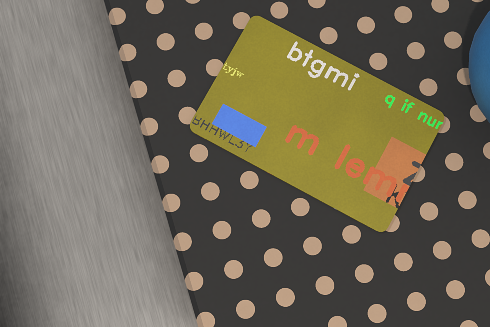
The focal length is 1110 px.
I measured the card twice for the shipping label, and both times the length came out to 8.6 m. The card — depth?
43.2 centimetres
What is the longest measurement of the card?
I think there's been a mix-up: it looks like 8.6 centimetres, not 8.6 m.
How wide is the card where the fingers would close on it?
5.4 centimetres
